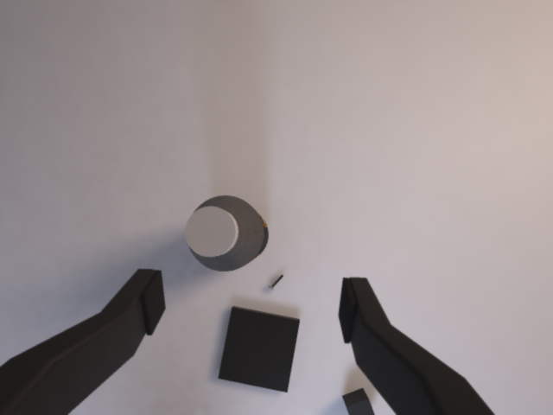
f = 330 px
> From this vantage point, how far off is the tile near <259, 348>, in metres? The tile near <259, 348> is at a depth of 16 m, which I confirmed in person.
I think there's been a mix-up: it looks like 0.339 m, not 16 m.
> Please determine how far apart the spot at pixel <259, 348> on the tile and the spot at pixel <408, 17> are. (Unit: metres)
0.402 m
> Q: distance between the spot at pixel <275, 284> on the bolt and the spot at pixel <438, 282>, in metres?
0.173 m
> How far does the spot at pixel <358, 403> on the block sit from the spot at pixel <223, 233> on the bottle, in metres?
0.239 m
